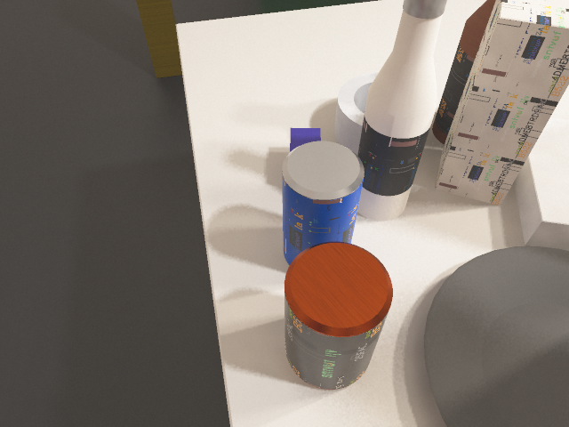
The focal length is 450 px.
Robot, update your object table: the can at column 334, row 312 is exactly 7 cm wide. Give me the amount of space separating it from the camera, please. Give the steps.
Physical size = 7.0 cm, as given
Opposite edges: (284, 315), (387, 315)
Apparent size = 387 - 284 = 103 px
Depth = focal length * physical size / apparent size = 450 * 7.0 / 103 = 30.6 cm
